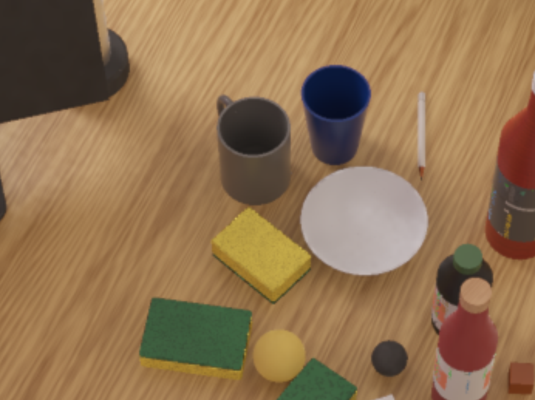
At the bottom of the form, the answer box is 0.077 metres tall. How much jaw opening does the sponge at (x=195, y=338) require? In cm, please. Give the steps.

Depth: about 195.3 cm
Opposite edges: (190, 373), (200, 302)
Size in pixels = sqrt((200 - 190)^2 + (373 - 302)^2) = 72 px
Focal length: about 1800 px
Actual size = depth * size in pixels / focal length = 195.3 * 72 / 1800 = 7.8 cm
